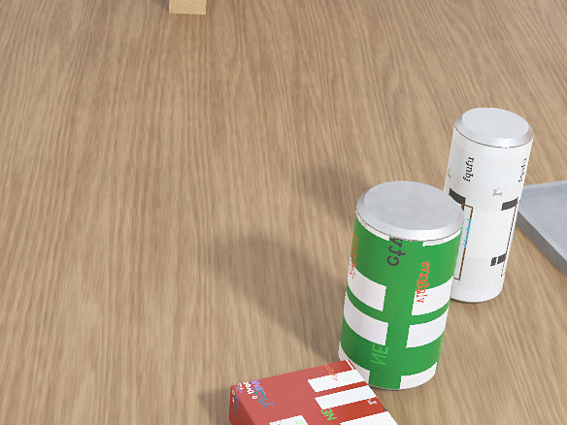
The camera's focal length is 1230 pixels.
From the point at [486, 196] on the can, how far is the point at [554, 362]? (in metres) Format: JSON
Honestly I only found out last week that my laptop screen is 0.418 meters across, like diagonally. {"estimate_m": 0.121}
